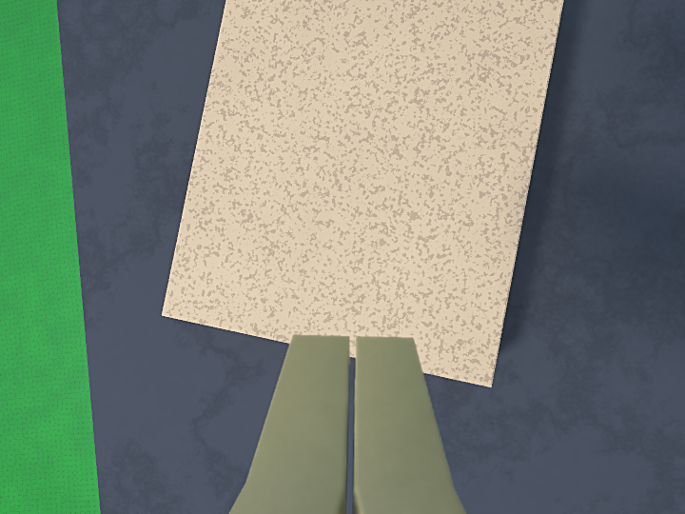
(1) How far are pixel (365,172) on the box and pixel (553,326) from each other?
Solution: 13.9 cm
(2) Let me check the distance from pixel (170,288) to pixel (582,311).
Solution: 22.2 cm
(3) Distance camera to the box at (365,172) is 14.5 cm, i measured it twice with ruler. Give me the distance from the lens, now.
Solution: 14.5 cm
